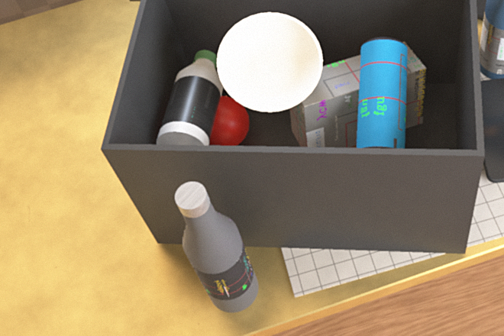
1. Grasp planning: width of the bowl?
117mm
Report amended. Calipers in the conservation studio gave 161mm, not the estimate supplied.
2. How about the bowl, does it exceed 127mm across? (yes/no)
yes
